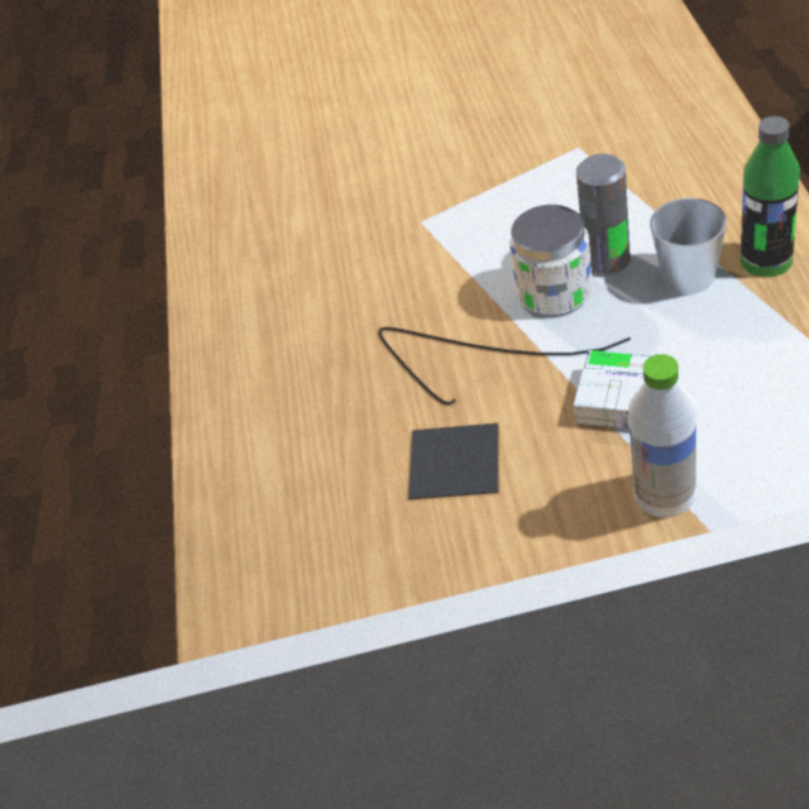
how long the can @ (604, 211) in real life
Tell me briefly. Roughly 136 mm at its longest.
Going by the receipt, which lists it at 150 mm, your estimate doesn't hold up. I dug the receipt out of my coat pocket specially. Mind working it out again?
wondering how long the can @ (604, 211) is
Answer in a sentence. No need to estimate: it's 150 mm.
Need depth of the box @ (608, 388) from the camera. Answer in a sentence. The depth is 1315 mm.
